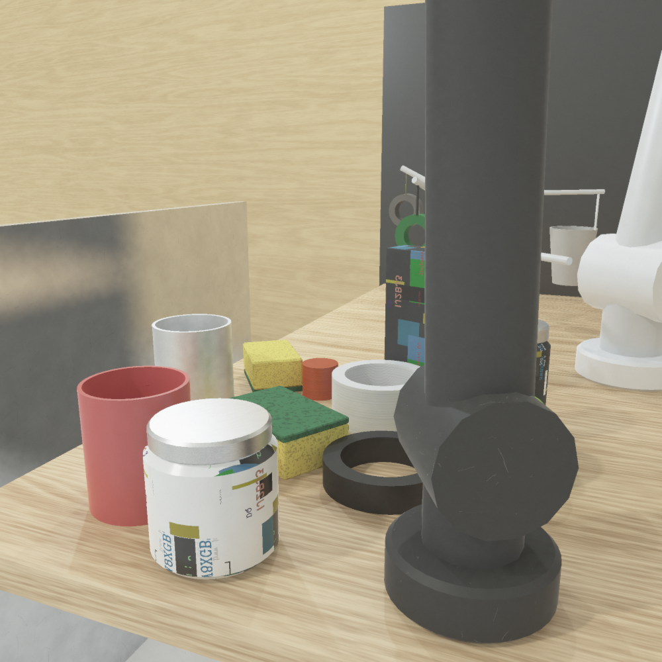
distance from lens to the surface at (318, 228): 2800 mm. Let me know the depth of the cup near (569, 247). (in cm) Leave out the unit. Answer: 87.5
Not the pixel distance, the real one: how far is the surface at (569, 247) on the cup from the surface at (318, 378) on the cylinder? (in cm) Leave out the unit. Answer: 44.3
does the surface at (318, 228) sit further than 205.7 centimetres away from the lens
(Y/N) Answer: Y.
